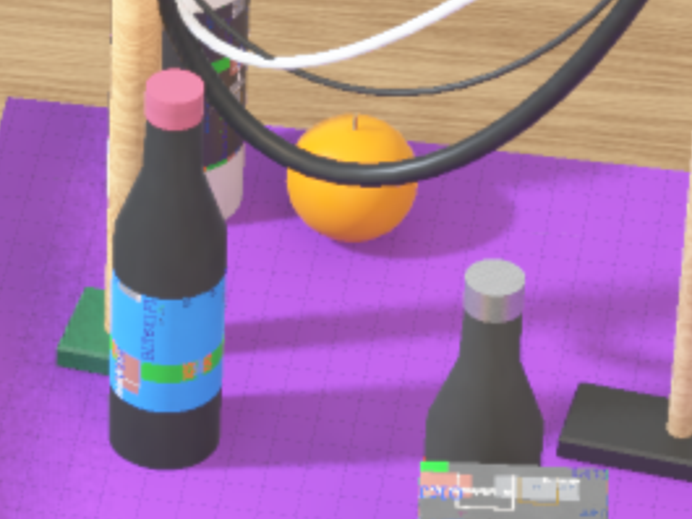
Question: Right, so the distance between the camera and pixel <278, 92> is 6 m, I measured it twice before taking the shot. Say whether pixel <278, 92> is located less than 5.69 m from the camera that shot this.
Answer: No.

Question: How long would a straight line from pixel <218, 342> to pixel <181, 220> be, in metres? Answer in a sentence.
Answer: I get 0.1 m.

